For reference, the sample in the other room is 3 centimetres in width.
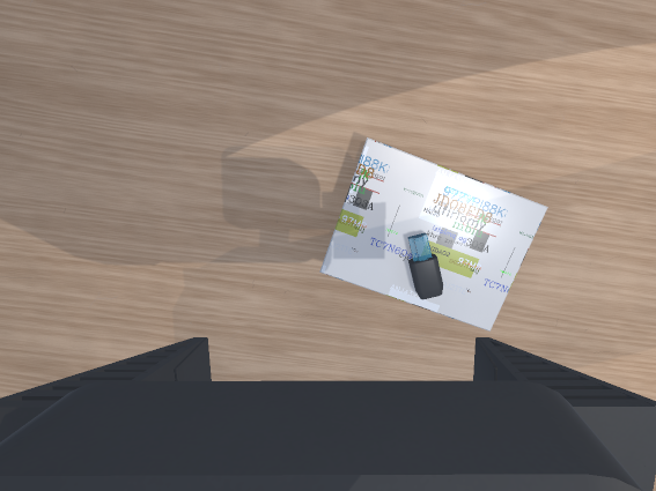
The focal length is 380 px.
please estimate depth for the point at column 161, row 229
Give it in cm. The point at column 161, row 229 has a depth from the camera of 28.9 centimetres.
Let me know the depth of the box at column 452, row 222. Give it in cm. The camera is separated from the box at column 452, row 222 by 23.3 centimetres.
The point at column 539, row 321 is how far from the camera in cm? The depth at the point at column 539, row 321 is 27.1 centimetres.
